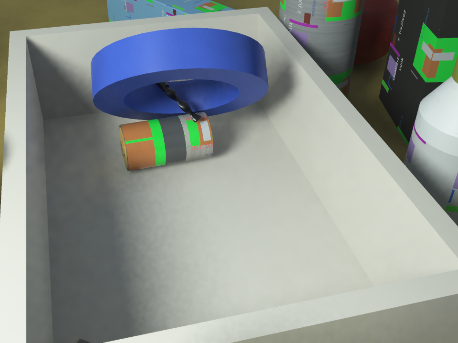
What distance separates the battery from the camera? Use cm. 39.1 cm
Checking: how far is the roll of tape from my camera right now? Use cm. 31.9 cm
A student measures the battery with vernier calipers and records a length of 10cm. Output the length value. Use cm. 10 cm
